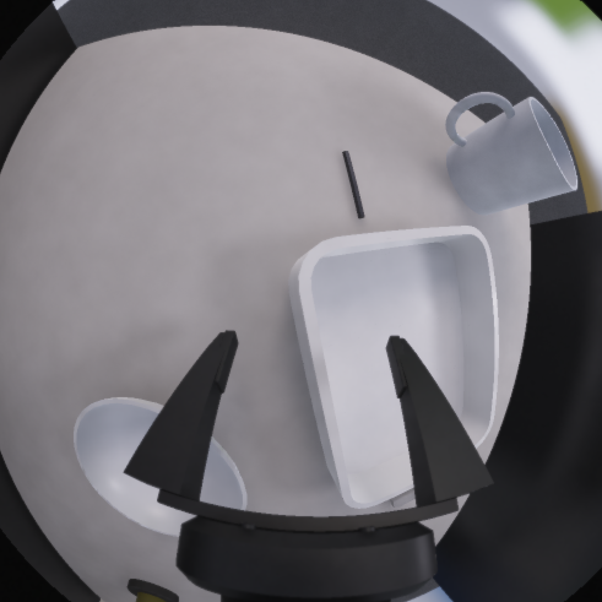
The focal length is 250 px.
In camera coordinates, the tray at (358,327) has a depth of 6.9 in.
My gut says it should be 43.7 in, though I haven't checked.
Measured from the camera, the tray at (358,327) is 6.9 in away.
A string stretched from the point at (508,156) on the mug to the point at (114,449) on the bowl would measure 15.8 in.
